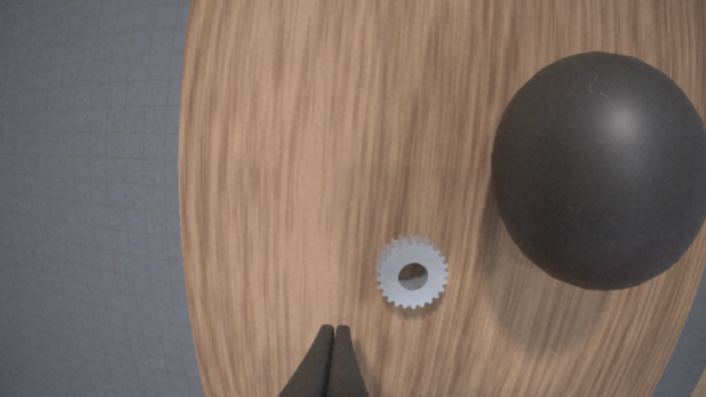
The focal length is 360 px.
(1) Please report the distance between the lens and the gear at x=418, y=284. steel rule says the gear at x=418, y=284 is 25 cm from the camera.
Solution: It's 25 cm, as stated.
